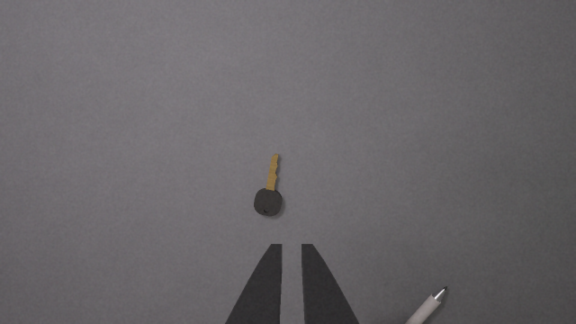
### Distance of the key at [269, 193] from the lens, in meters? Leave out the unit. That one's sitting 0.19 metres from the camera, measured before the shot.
0.19

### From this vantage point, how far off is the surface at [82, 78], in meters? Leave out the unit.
0.181

